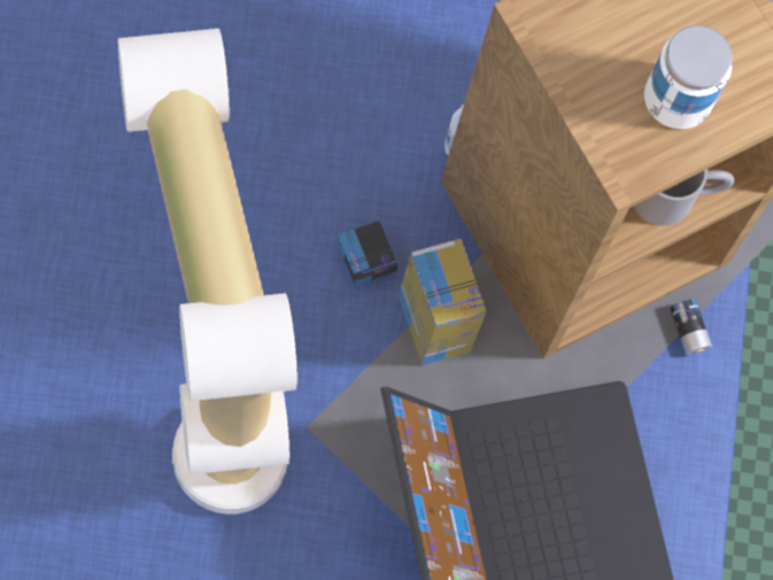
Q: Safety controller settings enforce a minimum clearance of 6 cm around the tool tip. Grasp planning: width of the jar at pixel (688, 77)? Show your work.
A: Distance ≈ 276.5 cm
Endpoints: (657, 61), (719, 92)
Size in the image = √((719 − 657)² + (92 − 61)²) = 69 px
Focal length ≈ 2770 px
Physical size = distance × size in the image / focal length = 276.5 × 69 / 2770 = 6.9 cm
